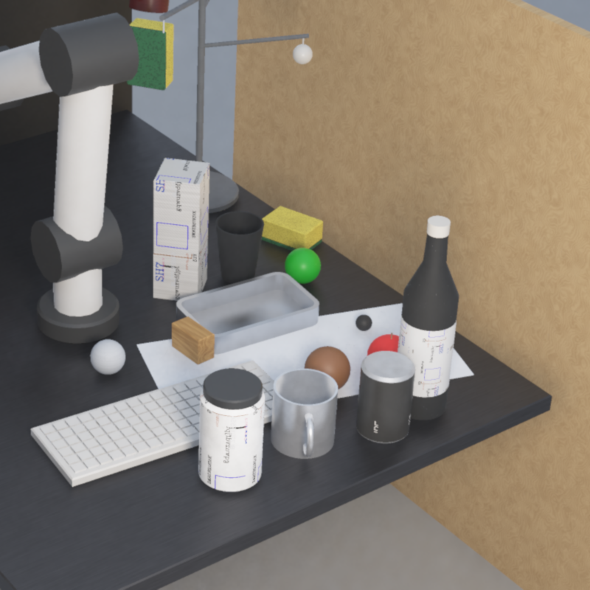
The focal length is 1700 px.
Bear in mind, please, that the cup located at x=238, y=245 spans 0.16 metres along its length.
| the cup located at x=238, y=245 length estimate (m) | 0.16 |
